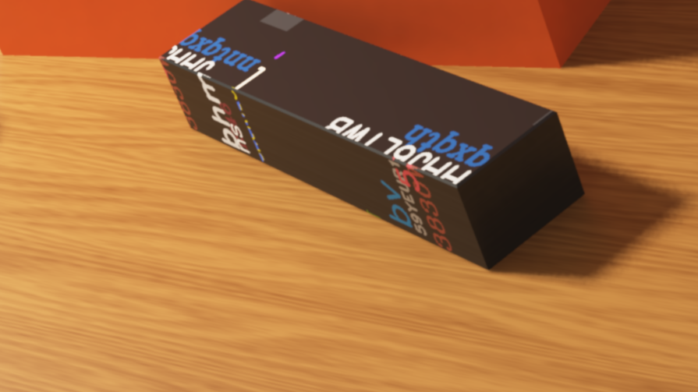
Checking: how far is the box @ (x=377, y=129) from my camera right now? 70.5 cm
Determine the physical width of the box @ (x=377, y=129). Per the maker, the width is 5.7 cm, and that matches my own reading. 5.7 cm
